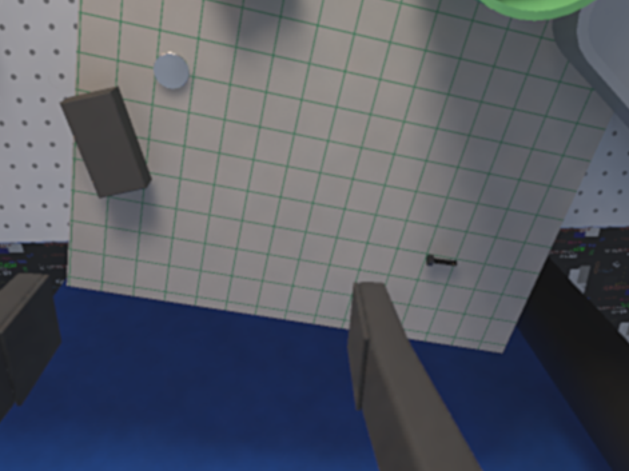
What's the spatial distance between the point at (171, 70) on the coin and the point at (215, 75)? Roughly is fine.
From the point at (171, 70) on the coin to the point at (215, 75) it is 2 cm.
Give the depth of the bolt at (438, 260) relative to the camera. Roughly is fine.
The range from the camera to the bolt at (438, 260) is 33 cm.
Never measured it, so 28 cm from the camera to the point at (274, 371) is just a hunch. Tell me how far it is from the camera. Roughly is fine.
Along the camera's viewing axis, the point at (274, 371) is 72 cm out.
